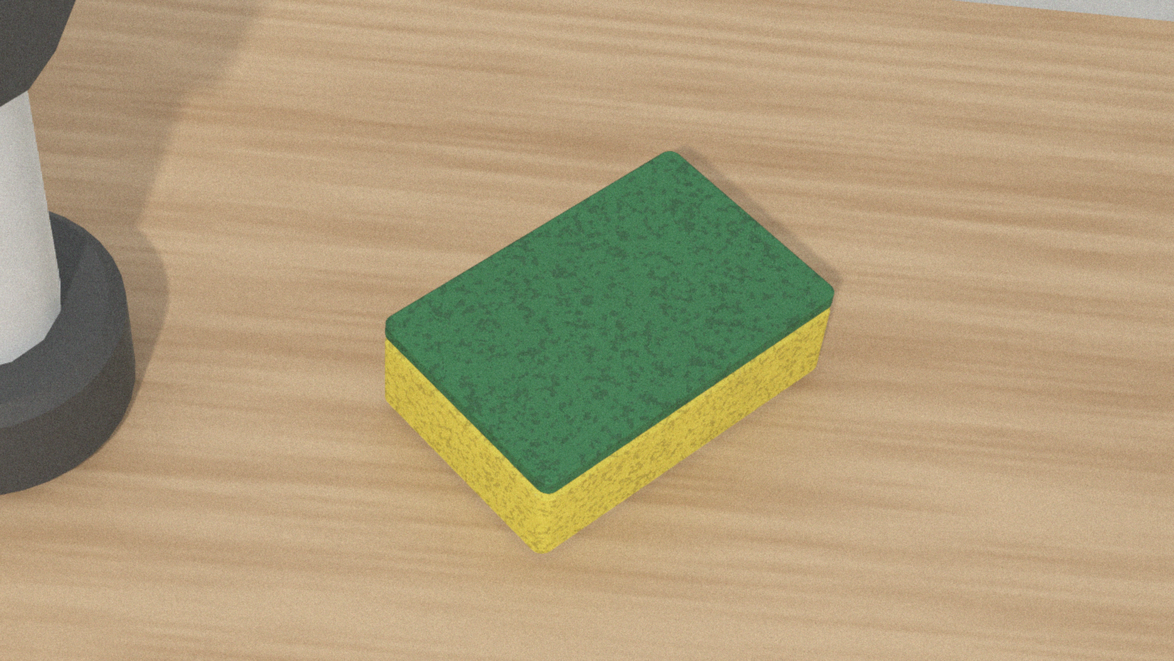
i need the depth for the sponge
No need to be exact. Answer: 56 centimetres
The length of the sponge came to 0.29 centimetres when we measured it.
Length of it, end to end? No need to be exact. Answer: 0.29 centimetres can't be right. It looks like about 10 centimetres.
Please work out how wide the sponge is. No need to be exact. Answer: 7 centimetres
